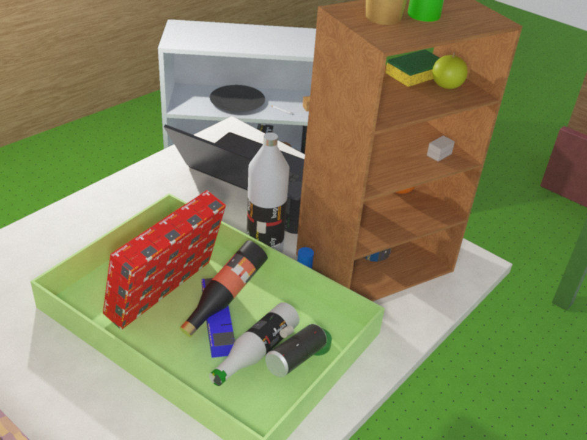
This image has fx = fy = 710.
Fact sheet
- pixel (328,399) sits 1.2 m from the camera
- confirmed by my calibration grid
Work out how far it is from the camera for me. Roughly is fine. 1.2 m
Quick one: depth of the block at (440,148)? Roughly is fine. roughly 1.3 m
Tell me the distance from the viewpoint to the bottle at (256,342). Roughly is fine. roughly 1.2 m
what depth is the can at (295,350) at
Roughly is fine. roughly 1.2 m
